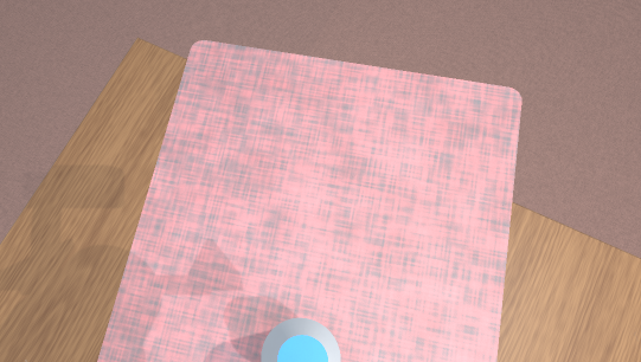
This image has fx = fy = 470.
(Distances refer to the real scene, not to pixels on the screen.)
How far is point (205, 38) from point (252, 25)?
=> approximately 14.7 centimeters
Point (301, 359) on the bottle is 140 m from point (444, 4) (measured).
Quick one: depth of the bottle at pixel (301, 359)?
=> approximately 27.2 centimeters
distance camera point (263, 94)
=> approximately 52.9 centimeters
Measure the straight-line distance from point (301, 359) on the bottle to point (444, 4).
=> Roughly 140.8 centimeters. The 140 m figure must have the wrong number or unit.
